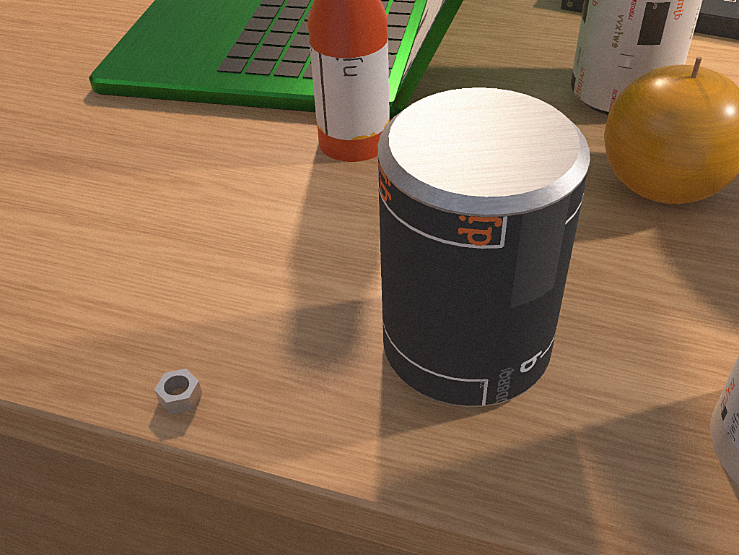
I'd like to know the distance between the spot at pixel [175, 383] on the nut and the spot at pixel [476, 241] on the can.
Around 0.152 m, point to point.
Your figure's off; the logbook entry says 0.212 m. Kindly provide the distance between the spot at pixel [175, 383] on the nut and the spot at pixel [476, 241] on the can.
According to the information above, 0.212 m.
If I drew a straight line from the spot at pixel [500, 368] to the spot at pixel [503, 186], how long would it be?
0.116 m
